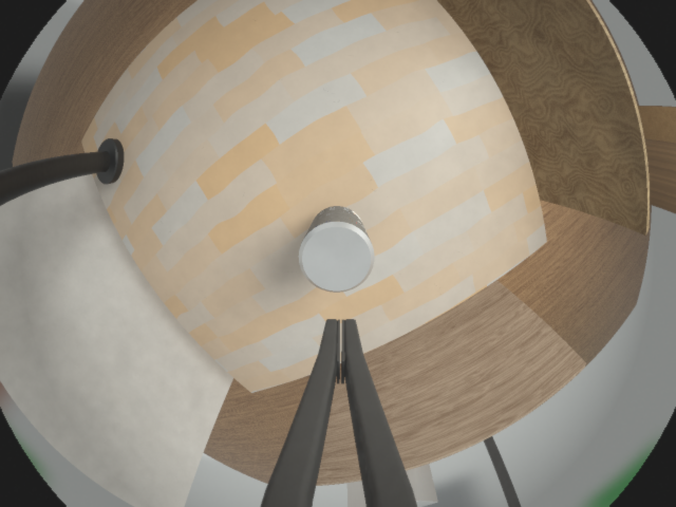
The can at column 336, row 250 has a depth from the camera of 216 millimeters.
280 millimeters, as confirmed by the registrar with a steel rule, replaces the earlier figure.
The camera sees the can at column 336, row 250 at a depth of 280 millimeters.
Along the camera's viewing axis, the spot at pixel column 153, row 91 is 303 millimeters out.
